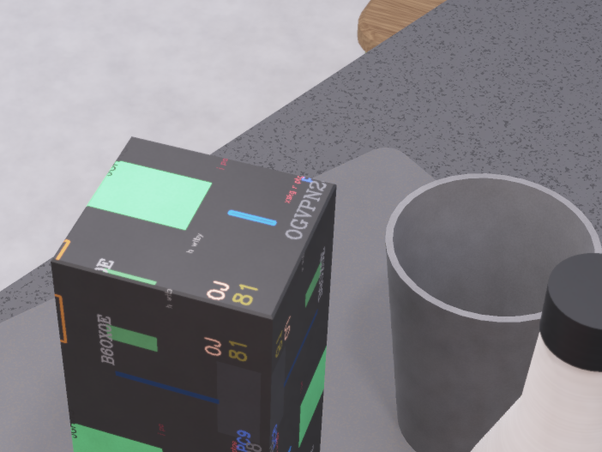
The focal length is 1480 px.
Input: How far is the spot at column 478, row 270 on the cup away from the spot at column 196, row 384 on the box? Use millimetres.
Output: about 220 mm
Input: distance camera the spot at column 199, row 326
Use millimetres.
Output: about 455 mm
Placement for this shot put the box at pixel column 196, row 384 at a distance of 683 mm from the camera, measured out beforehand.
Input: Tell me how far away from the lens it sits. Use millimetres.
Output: 683 mm
